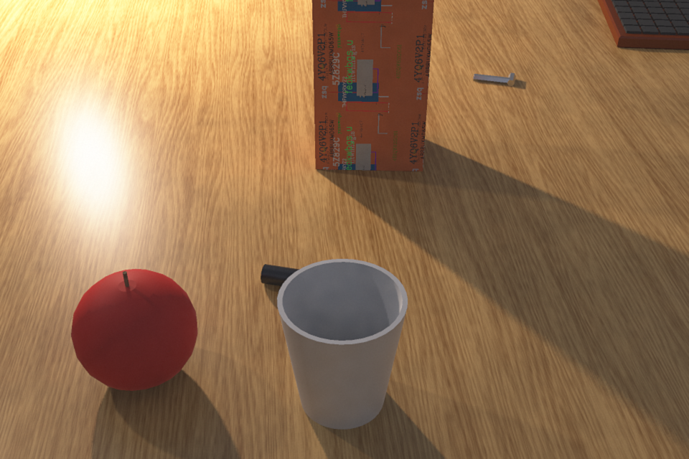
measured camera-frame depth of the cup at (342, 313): 530mm.
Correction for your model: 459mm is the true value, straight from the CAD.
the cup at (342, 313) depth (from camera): 459mm.
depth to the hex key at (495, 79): 763mm.
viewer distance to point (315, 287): 447mm.
